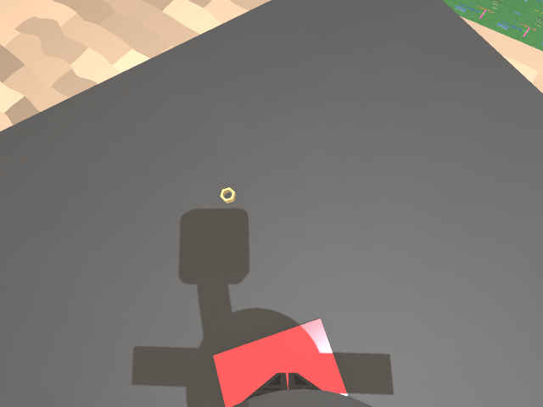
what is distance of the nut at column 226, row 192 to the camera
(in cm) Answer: 25.8 cm.
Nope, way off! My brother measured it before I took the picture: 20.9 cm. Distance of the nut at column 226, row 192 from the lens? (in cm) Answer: 20.9 cm.
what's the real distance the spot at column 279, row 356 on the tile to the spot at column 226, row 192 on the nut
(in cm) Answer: 9.5 cm.
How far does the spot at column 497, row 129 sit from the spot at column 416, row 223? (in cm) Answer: 8 cm.
